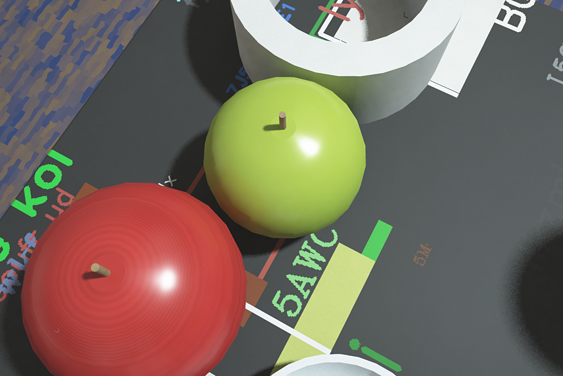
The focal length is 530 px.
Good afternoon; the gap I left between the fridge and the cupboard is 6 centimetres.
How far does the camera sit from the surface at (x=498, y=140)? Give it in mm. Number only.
261
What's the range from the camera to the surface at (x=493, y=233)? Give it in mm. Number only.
246
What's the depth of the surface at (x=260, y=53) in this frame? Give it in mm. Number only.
233
